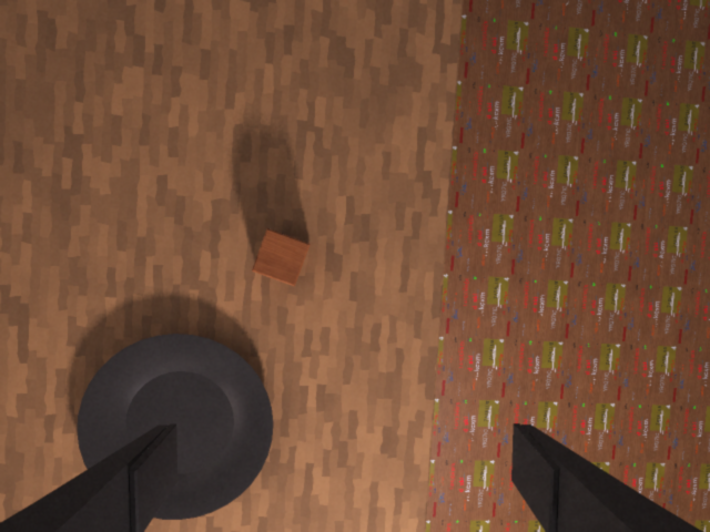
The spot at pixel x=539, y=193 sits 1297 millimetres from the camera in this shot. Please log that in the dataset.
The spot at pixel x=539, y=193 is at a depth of 1297 millimetres.
